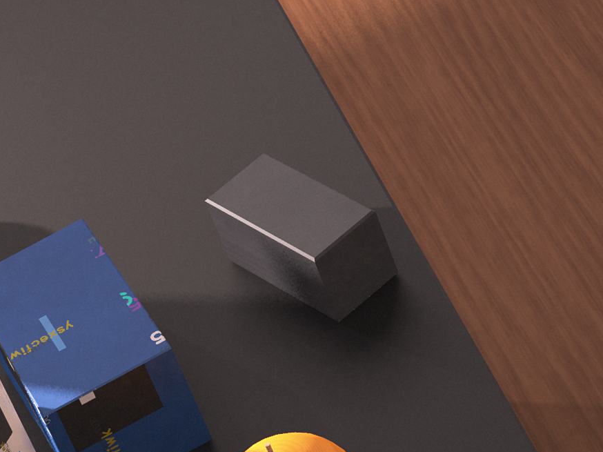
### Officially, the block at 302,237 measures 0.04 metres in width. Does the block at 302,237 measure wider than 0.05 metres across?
no

